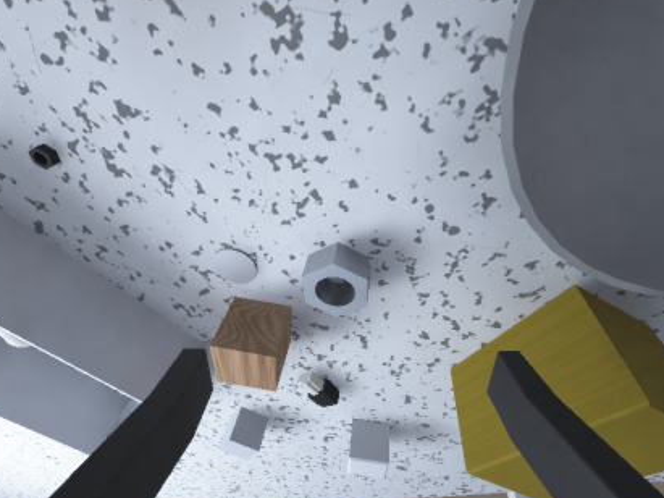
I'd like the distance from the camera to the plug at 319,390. 23.9 cm
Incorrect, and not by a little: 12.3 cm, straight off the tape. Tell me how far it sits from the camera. 12.3 cm
